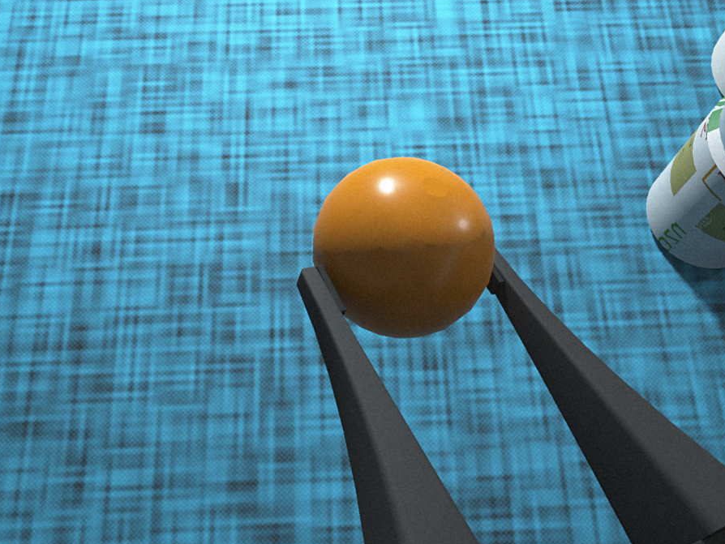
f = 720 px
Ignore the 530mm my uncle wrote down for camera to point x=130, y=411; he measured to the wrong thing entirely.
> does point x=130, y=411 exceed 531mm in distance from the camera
No.
